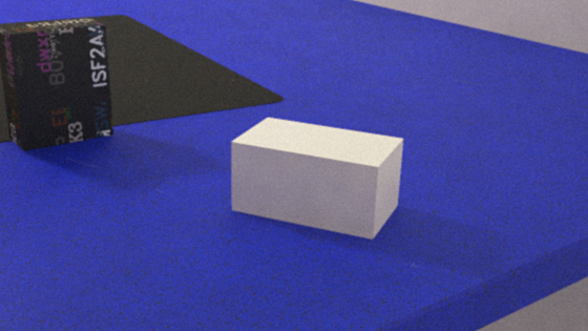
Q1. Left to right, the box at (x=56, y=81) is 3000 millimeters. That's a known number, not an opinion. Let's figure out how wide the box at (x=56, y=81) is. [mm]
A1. I think there's been a mix-up: it looks like 73 millimeters, not 3000 millimeters.

